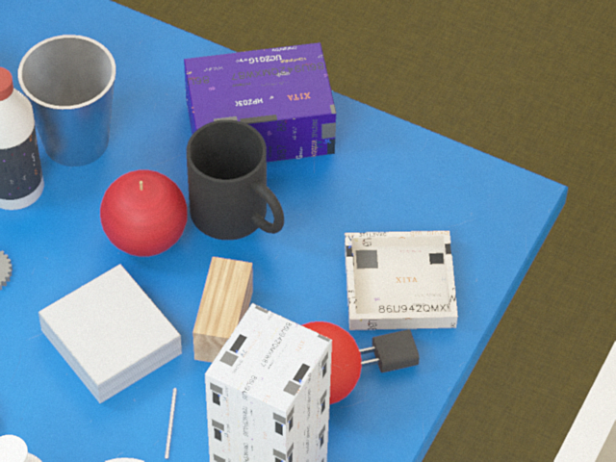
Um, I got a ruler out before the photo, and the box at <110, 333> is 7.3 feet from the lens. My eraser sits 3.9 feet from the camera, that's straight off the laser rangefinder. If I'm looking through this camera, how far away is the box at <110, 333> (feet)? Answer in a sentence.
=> I'll go with the given 7.3 feet.
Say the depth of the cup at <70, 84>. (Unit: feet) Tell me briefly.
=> 7.9 feet from the camera.
